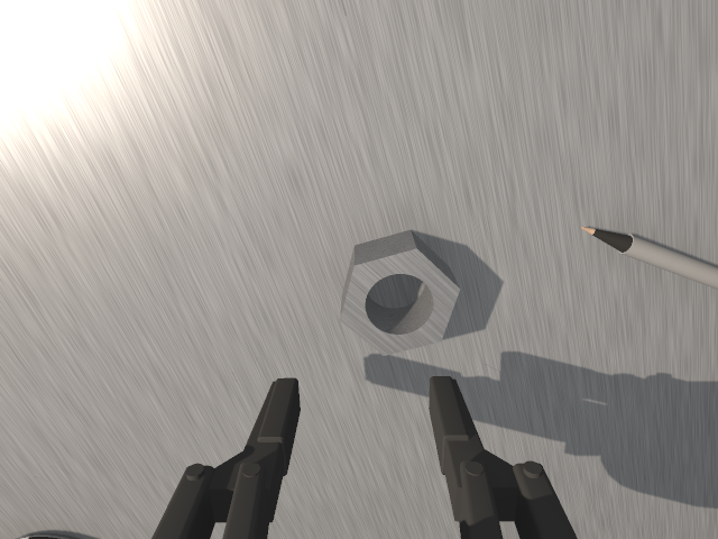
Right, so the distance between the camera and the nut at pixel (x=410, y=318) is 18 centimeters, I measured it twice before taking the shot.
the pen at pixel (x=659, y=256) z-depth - 17 centimeters
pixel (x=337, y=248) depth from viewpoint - 18 centimeters
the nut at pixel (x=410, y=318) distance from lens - 18 centimeters
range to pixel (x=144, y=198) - 17 centimeters
